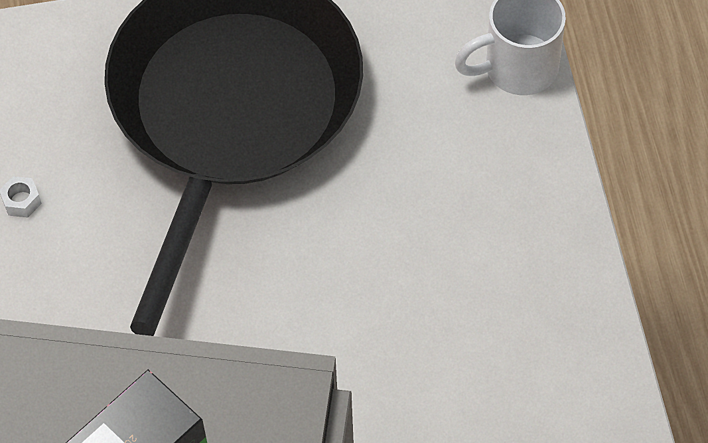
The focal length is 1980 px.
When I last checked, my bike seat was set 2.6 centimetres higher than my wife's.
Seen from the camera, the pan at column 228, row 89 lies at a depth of 187.2 centimetres.
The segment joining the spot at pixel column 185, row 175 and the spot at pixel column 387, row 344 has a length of 25.5 centimetres.
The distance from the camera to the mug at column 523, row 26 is 188.6 centimetres.
